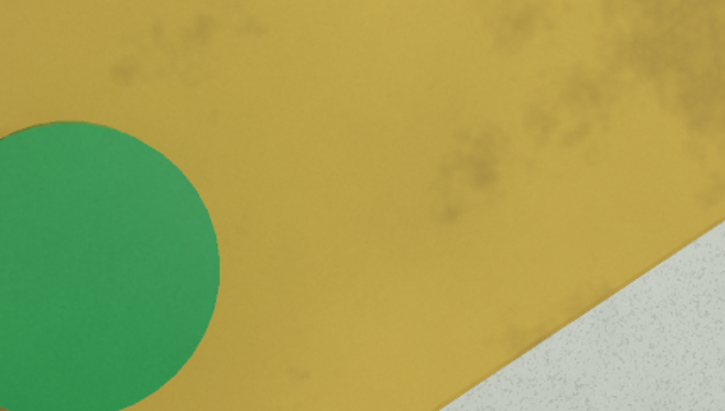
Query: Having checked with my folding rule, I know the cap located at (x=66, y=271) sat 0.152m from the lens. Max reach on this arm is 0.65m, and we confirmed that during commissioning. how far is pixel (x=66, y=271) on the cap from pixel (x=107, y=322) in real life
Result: 0.01m
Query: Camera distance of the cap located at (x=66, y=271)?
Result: 0.152m
